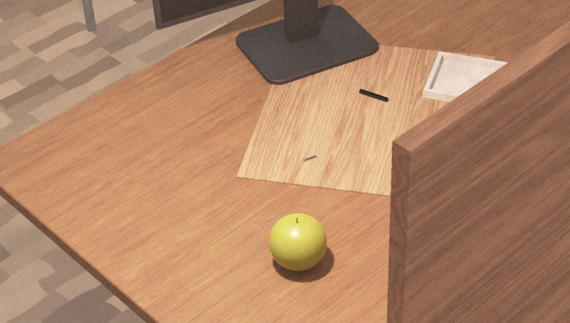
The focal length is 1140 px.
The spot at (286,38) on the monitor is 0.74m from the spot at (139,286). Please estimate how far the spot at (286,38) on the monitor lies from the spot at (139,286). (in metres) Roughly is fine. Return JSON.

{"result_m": 0.74}

